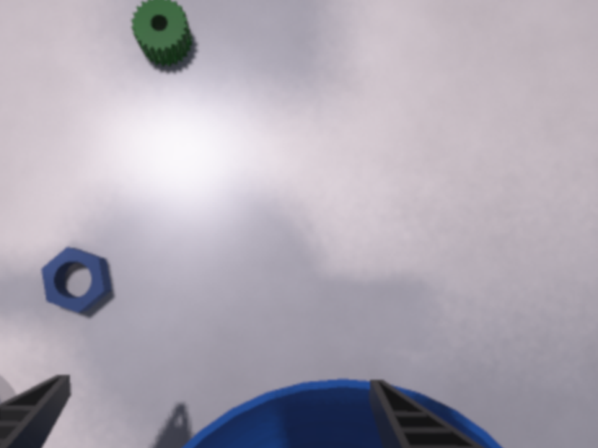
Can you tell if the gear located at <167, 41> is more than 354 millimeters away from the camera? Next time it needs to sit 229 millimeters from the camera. No.
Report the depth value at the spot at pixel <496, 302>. 266 millimeters.
